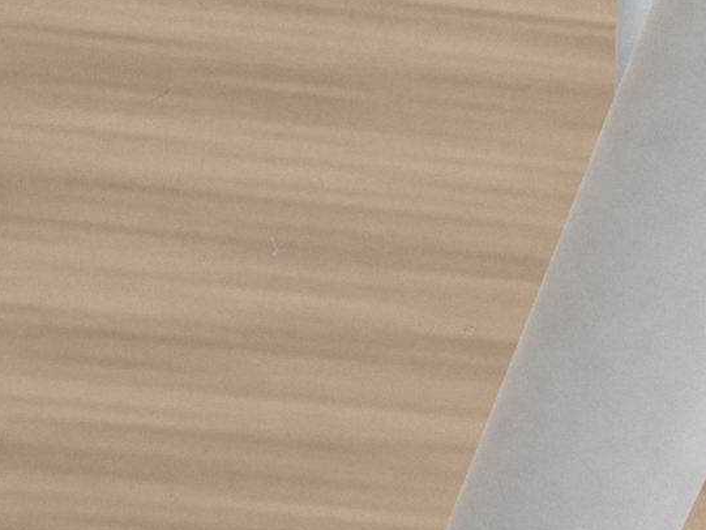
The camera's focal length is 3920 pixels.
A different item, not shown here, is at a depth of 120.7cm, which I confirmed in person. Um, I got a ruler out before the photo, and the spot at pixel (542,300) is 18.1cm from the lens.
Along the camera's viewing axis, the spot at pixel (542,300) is 18.1cm out.
